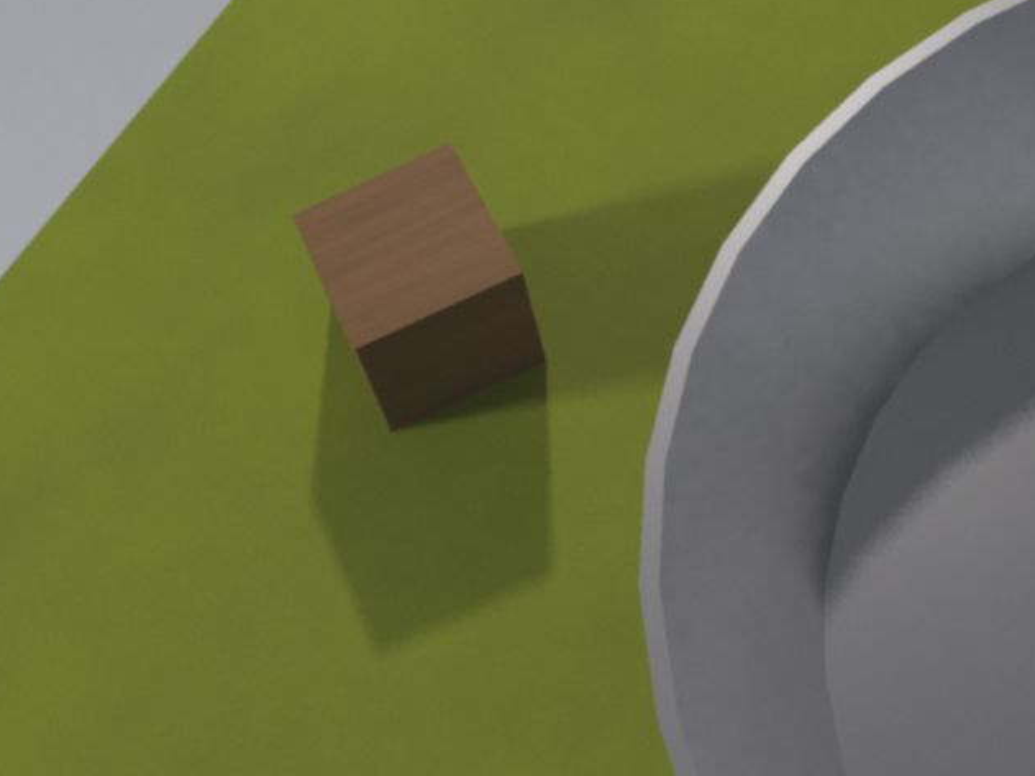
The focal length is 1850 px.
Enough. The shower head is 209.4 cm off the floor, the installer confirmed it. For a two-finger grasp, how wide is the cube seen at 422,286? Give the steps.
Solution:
Distance ≈ 33.4 cm
Edges: (340, 324), (507, 247)
Size in pixels = √((507 - 340)² + (324 - 247)²) = 184 px
Real size = distance · size in pixels / focal length = 33.4 · 184 / 1850 = 3.3 cm
